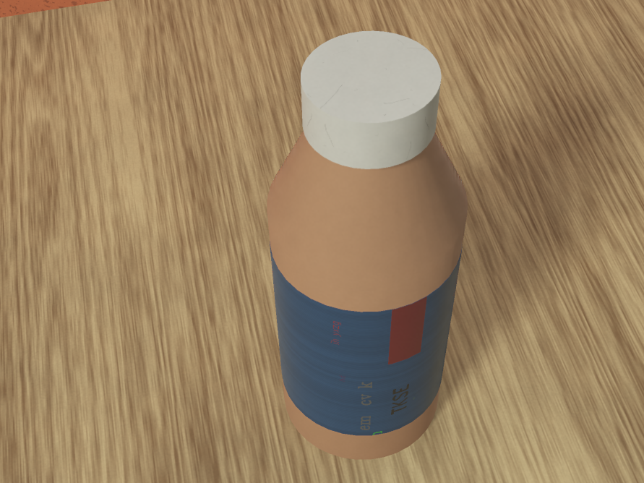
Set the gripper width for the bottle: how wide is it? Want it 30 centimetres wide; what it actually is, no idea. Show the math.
Depth ≈ 23.3 cm
Edge pixels: (269, 230), (460, 258)
Size in pixels = √((460 − 269)² + (258 − 230)²) = 193 px
Focal length ≈ 950 px
True size = depth × size in pixels / focal length = 23.3 × 193 / 950 = 4.7 cm
